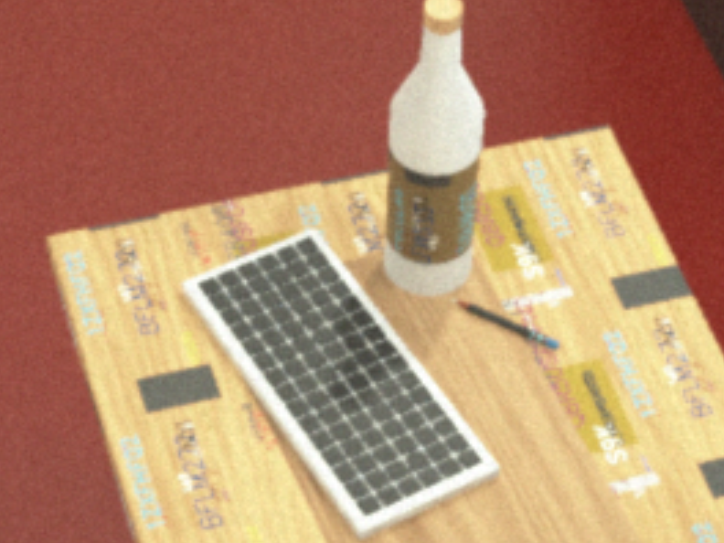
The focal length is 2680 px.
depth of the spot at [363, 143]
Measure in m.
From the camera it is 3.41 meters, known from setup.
Based on your figure, 3.41 meters.
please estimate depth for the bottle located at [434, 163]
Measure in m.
The depth is 2.18 meters.
